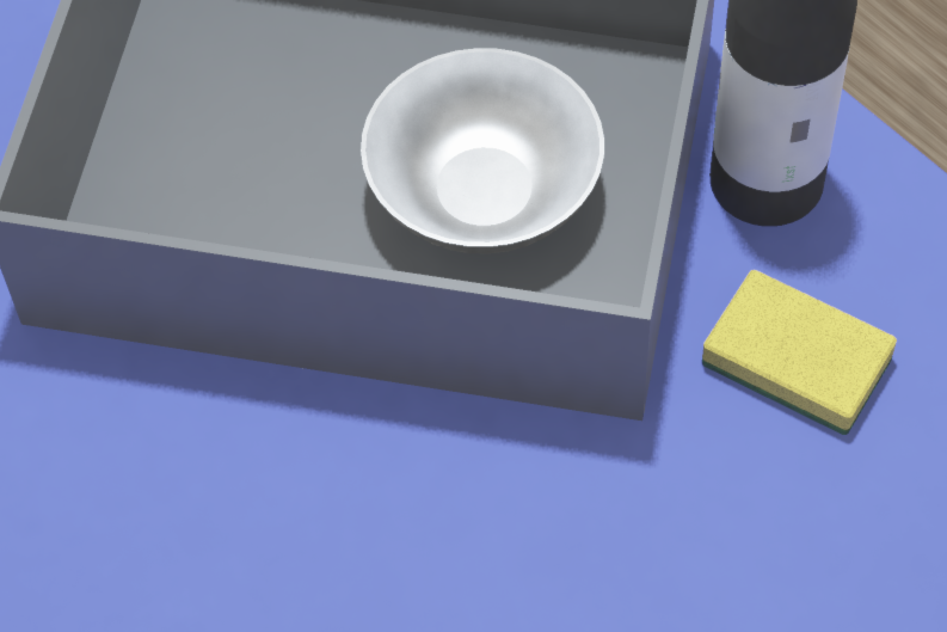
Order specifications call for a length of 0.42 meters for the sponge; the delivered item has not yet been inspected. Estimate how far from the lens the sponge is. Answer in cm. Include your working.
Physical size: about 10.5 cm
Opposite edges: (722, 313), (873, 388)
Size in the image = sqrt((873 - 722)^2 + (388 - 313)^2) = 169 px
Focal length: about 2300 px
Distance = focal length * physical size / size in the image = 2300 * 10.5 / 169 = 142.9 cm
